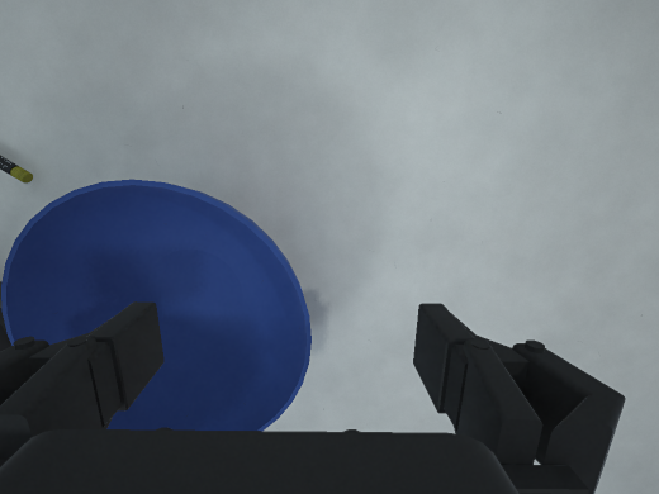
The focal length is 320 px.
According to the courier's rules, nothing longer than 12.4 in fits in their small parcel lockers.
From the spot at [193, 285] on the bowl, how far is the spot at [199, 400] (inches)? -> 3.7 in
